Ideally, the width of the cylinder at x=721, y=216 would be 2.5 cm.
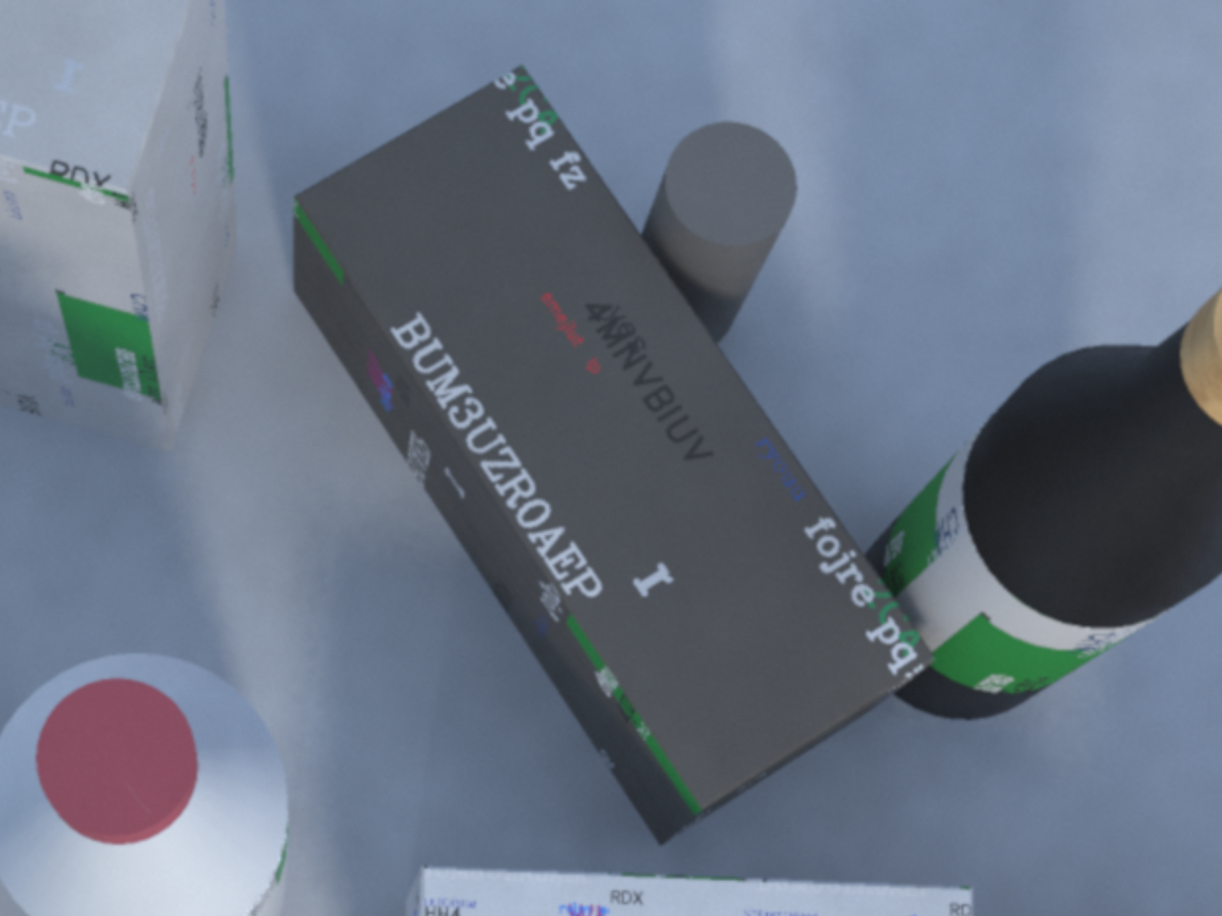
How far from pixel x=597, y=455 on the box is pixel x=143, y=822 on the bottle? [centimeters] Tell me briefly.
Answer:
Looks like 19.4 cm.
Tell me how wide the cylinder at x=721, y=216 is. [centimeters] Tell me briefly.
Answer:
My estimate is 3.2 cm.
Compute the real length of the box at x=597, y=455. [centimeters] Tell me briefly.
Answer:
About 18.6 cm, I think.
